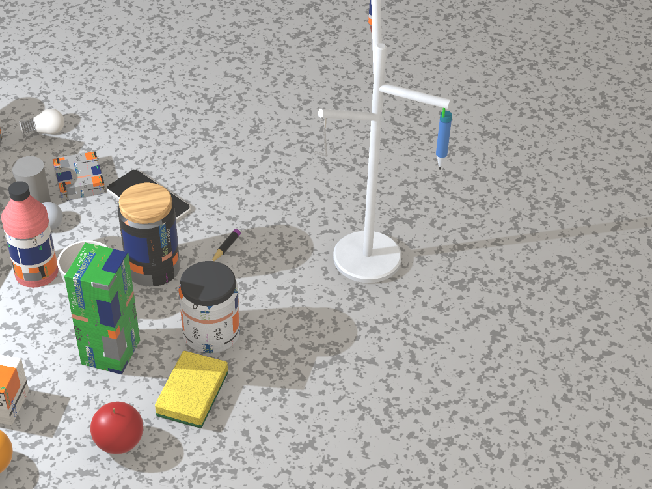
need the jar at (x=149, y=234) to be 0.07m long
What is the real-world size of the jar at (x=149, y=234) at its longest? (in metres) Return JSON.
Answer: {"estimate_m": 0.17}
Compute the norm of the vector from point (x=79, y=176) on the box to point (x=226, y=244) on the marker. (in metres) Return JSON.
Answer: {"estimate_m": 0.3}
